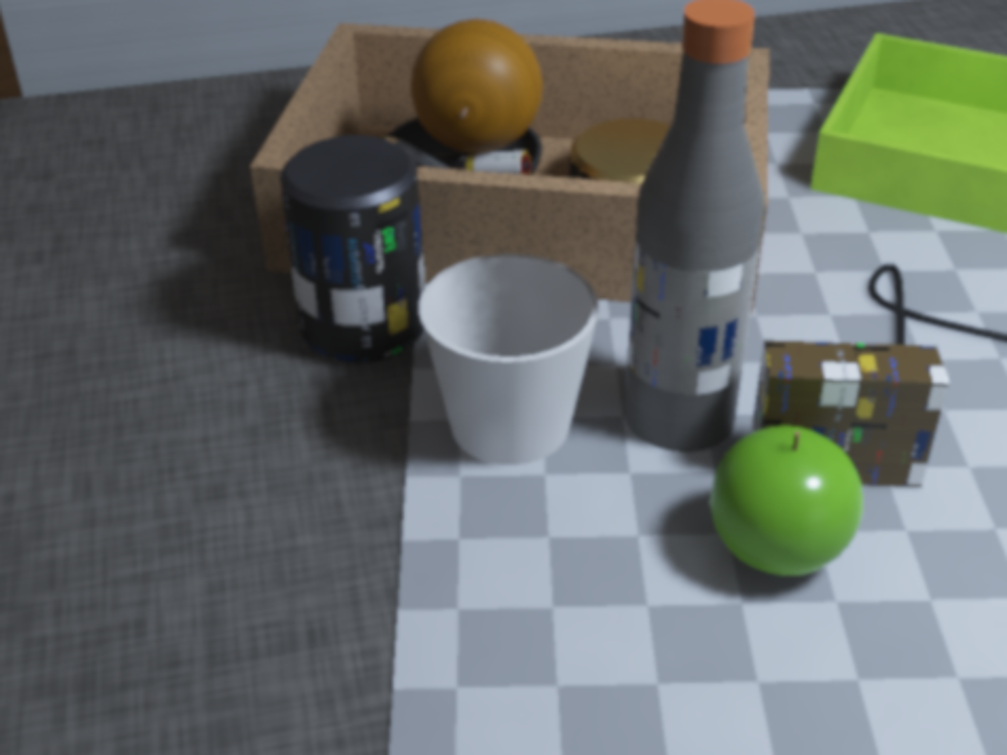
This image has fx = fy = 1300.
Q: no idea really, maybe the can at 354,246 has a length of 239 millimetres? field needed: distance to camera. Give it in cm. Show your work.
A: Actual size ≈ 12.5 cm
Opposite edges: (346, 135), (360, 361)
Size in the image = √((360 - 346)² + (361 - 135)²) = 226 px
Distance from the camera = focal length · actual size / size in the image = 1300 · 12.5 / 226 = 71.9 cm
